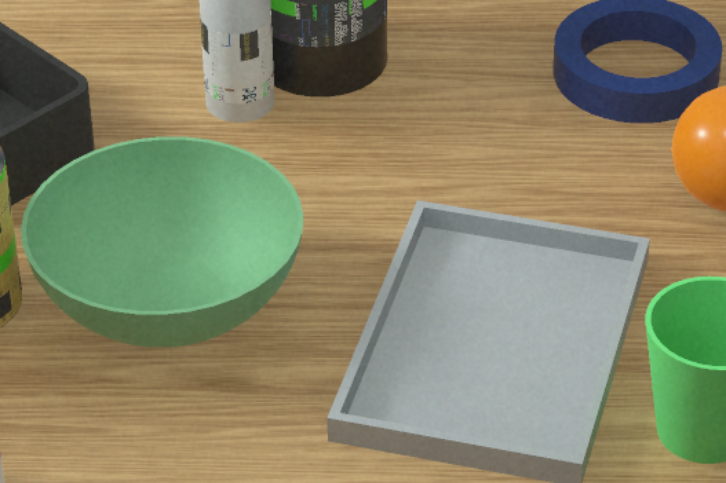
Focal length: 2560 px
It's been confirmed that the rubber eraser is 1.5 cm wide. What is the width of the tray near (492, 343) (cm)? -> About 15 cm across.
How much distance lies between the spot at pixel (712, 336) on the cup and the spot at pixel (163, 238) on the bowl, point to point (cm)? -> It comes to 35 cm.
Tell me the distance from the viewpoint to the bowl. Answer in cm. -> The bowl sits about 155 cm away.
